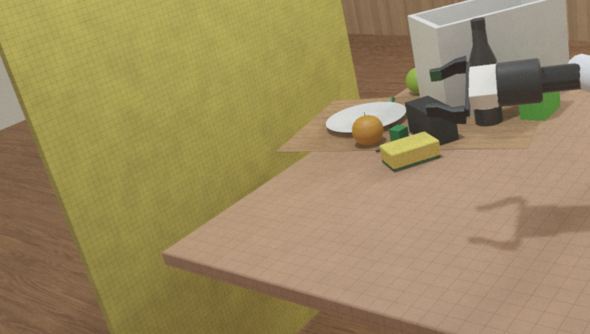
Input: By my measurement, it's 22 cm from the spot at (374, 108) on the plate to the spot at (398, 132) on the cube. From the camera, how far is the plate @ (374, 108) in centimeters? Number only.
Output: 150.7
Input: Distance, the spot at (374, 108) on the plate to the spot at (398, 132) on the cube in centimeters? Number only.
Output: 22
